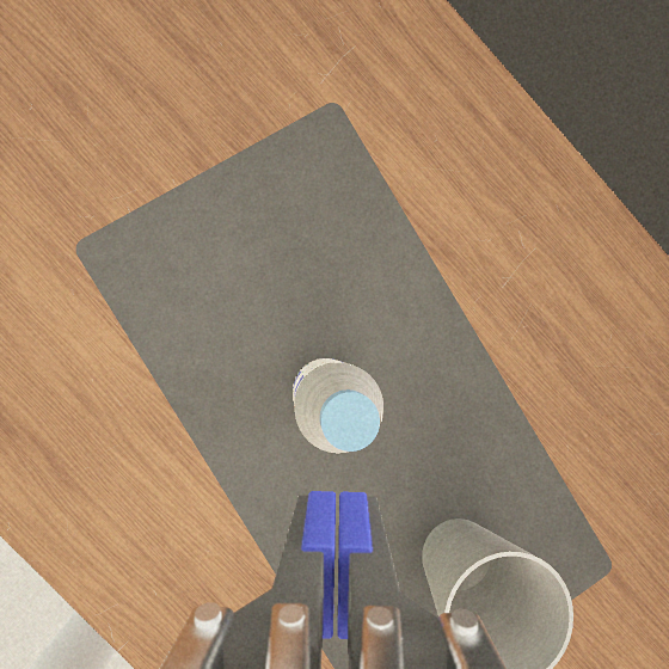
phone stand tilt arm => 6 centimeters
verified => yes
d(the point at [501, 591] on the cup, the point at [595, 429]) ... 17 centimeters
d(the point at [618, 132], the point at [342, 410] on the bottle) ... 61 centimeters
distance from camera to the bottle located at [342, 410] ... 23 centimeters
